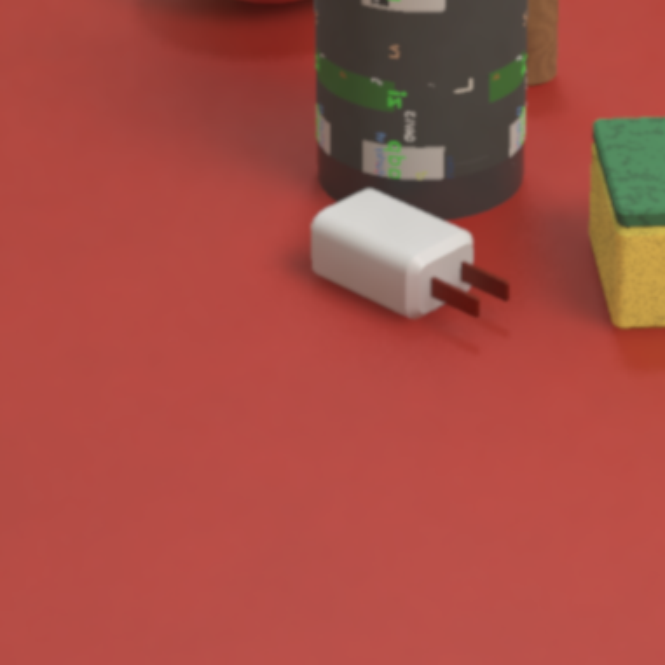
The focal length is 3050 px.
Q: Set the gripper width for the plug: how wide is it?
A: 3.1 centimetres
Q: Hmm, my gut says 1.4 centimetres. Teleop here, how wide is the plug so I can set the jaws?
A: 3.1 centimetres
